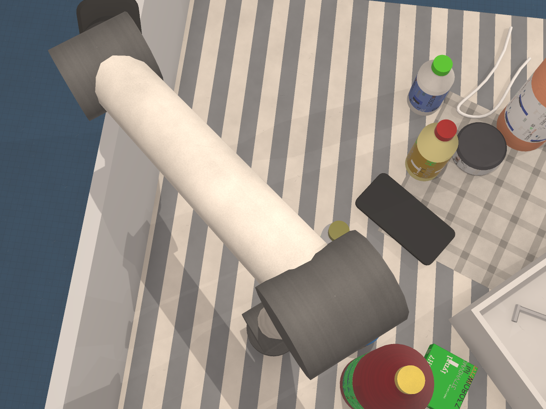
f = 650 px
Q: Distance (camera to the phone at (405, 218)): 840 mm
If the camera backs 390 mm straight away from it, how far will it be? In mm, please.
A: 1230 mm
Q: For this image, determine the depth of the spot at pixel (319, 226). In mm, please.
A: 843 mm
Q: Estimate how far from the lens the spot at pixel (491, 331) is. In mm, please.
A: 713 mm
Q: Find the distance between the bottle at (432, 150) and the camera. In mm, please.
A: 776 mm
